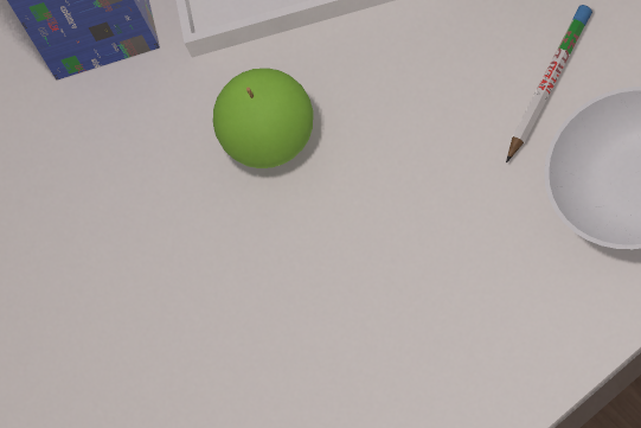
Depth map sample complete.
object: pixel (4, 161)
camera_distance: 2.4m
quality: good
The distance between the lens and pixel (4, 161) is 2.4m.
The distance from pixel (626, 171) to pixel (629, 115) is 0.04m.
